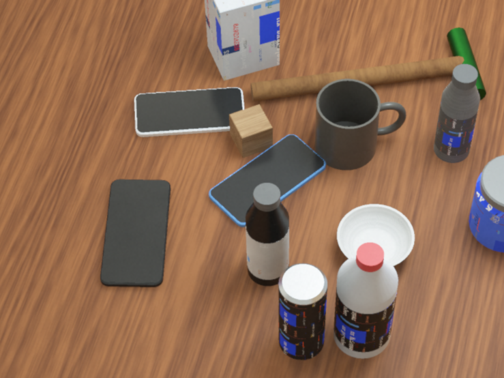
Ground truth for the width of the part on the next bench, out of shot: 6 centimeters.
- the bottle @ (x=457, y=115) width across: 5 centimeters
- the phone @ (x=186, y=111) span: 14 centimeters
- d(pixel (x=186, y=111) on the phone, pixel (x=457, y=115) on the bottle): 36 centimeters
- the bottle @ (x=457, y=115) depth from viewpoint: 157 centimeters
